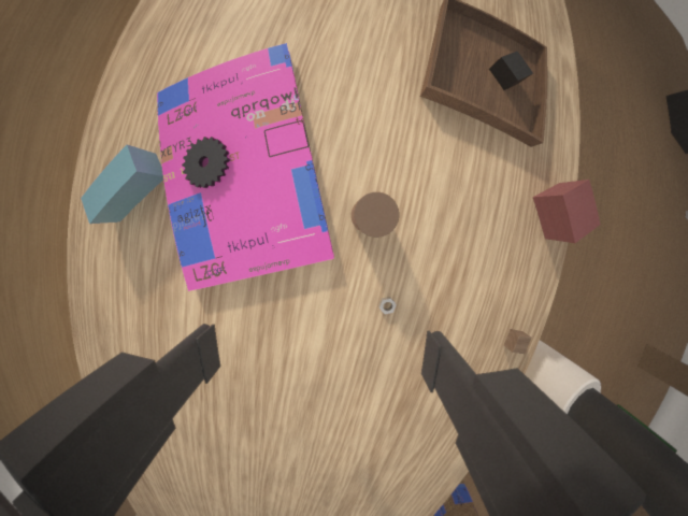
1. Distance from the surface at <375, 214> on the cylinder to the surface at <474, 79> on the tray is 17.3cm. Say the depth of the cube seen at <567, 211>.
17.5cm
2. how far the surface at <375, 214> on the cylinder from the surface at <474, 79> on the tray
17.3cm
